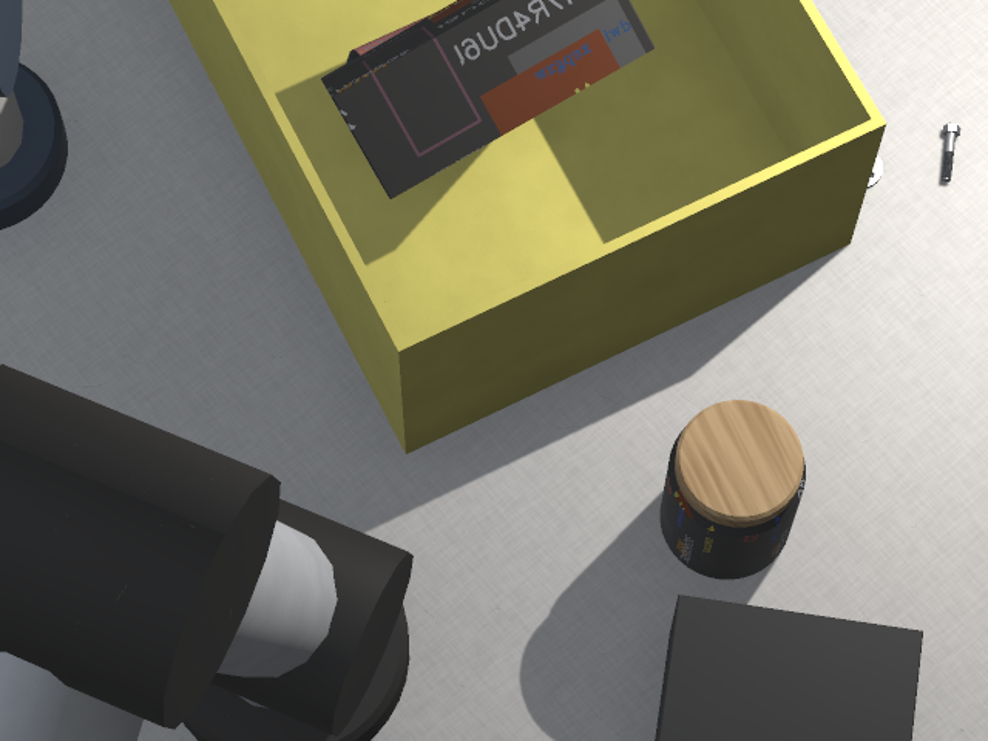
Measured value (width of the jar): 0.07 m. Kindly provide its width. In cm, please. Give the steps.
Actual span: about 7.0 cm (as stated)
There's nothing to calculate: the width is 7.0 cm.
